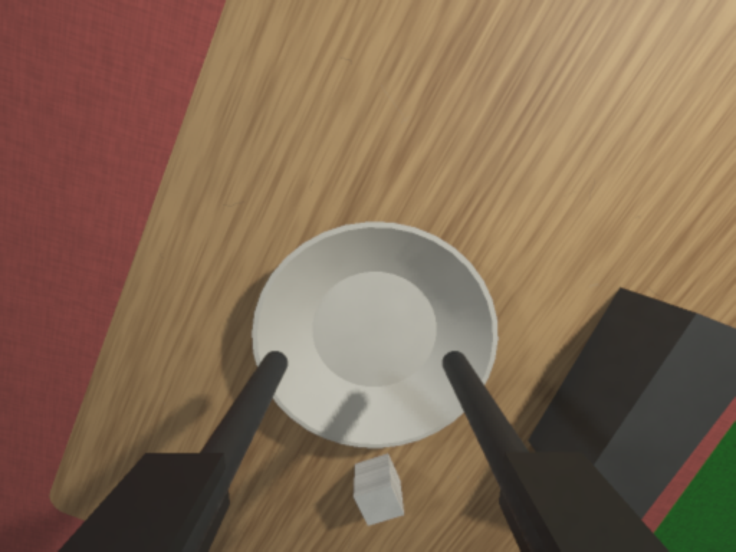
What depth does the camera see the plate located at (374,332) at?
roughly 20.9 centimeters
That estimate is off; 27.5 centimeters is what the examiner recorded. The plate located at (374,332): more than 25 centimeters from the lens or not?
yes
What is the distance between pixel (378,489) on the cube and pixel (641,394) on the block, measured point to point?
roughly 22.7 centimeters
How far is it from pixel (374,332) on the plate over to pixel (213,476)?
roughly 17.8 centimeters
